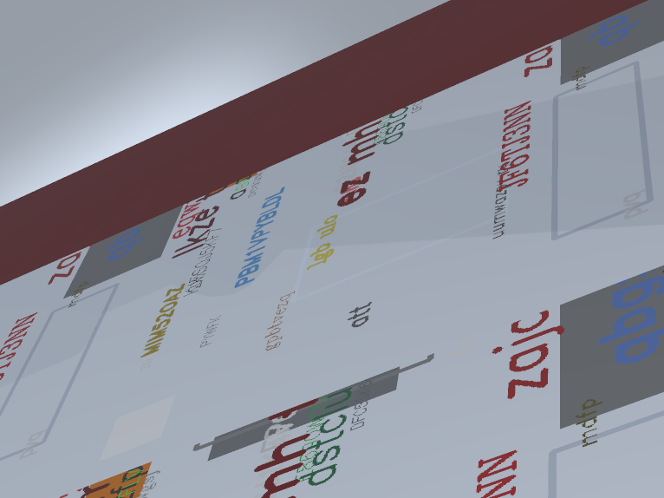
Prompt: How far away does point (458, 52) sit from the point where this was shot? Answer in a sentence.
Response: In camera coordinates, point (458, 52) has a depth of 4150 mm.

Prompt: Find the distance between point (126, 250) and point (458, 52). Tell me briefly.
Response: Straight-line distance, point (126, 250) to point (458, 52): 3092 mm.

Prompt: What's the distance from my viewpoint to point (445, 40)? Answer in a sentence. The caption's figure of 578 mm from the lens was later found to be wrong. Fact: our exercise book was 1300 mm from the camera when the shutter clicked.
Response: Point (445, 40) sits 4277 mm from the camera.

